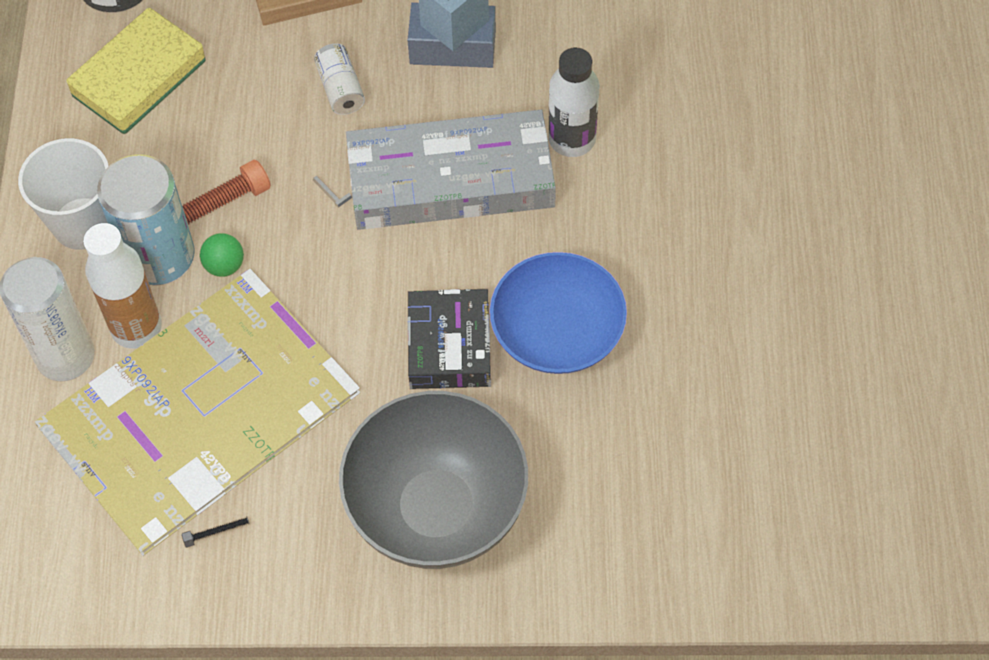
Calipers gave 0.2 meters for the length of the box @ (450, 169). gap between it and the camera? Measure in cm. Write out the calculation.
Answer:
Real size = 20.0 cm (from the question)
Edge pixels: (351, 180), (550, 158)
Apparent size = sqrt((550 - 351)**2 + (180 - 158)**2) = 200 px
Focal length ~ 1830 px
Distance = focal length * real size / apparent size = 1830 * 20.0 / 200 = 183.0 cm
